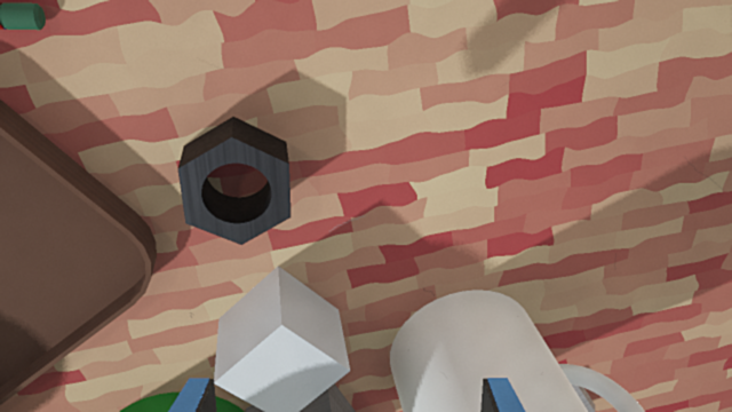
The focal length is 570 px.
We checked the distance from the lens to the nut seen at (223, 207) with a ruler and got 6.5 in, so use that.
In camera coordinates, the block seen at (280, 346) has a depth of 6.6 in.
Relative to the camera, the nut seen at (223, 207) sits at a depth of 6.5 in.
